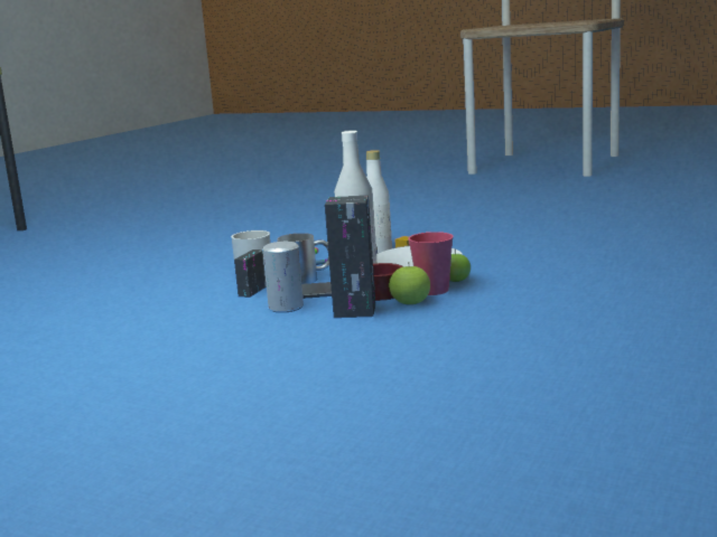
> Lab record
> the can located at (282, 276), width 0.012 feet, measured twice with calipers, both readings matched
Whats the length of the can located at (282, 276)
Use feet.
About 0.4 feet
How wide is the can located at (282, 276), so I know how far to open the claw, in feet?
That 0.012 feet doesn't fit this picture. I'd estimate 0.2 feet.
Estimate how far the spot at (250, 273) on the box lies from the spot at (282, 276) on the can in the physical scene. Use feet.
About 0.5 feet
